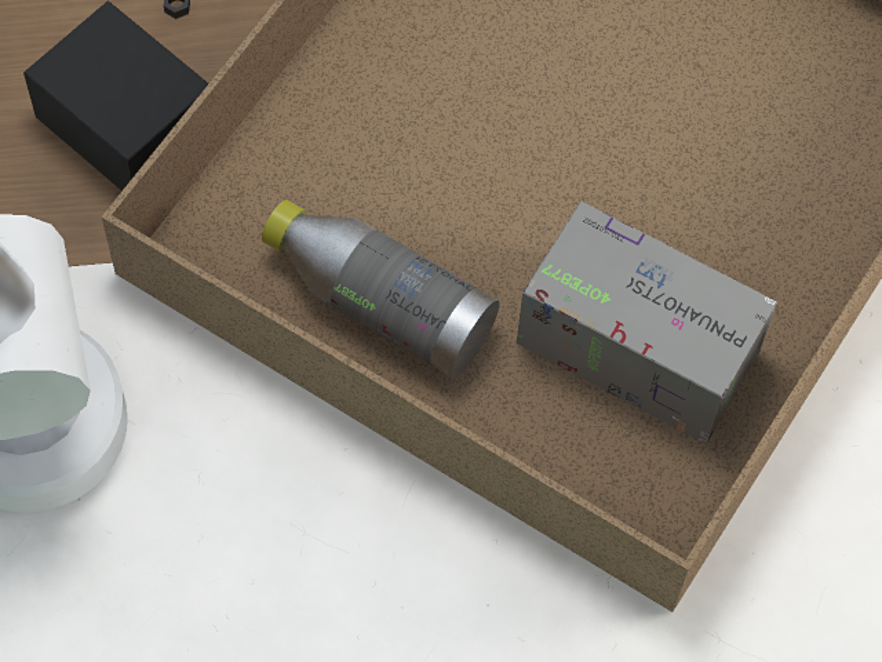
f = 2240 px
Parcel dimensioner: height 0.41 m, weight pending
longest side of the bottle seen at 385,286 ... 0.15 m.
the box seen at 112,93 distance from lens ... 1.38 m.
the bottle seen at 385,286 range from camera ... 1.33 m.
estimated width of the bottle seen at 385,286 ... 0.05 m.
